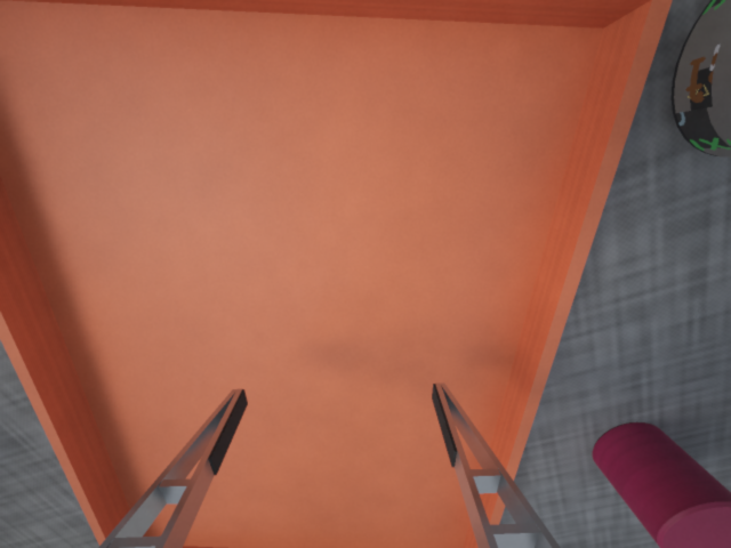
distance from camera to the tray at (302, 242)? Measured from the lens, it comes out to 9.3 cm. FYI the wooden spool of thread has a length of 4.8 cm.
9.3 cm.

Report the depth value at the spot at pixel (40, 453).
13.3 cm.

